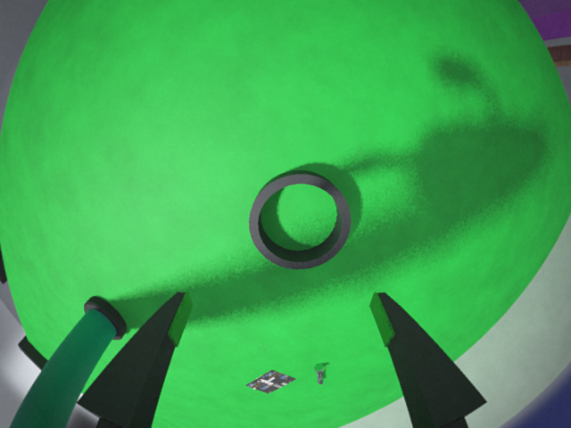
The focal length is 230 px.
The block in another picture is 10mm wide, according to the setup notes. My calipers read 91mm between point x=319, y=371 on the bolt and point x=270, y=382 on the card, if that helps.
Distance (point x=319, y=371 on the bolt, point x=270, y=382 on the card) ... 91mm
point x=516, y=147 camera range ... 171mm
